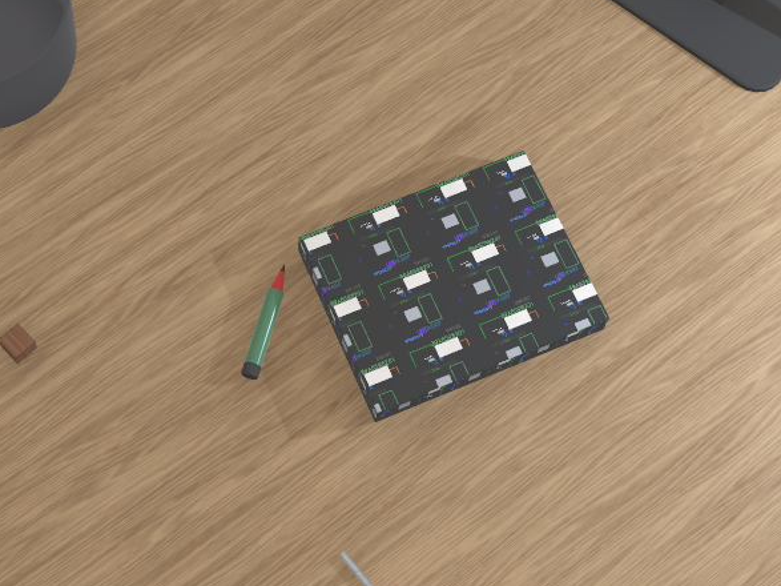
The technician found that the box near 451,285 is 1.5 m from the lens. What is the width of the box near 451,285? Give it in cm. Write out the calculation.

Depth = 150.0 cm (your figure)
Edges: (334, 331), (567, 236)
Span in the image = √((567 - 334)² + (331 - 236)²) = 252 px
Focal length ≈ 1830 px
Actual span = depth × span in the image / focal length = 150.0 × 252 / 1830 = 20.7 cm
